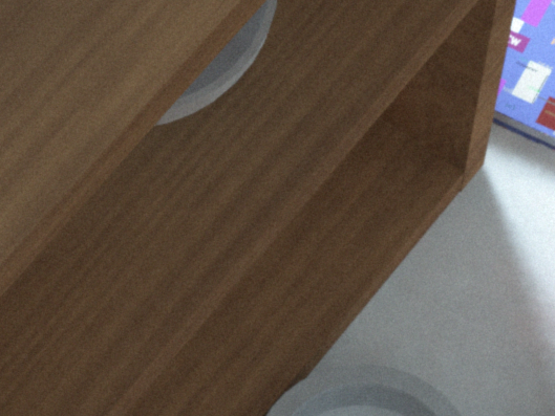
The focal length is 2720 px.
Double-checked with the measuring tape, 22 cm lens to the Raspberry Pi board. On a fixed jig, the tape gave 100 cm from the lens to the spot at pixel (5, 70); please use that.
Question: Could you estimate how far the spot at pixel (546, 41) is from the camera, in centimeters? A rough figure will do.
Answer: Approx. 156 cm

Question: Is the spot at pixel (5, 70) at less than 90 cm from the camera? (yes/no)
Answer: No

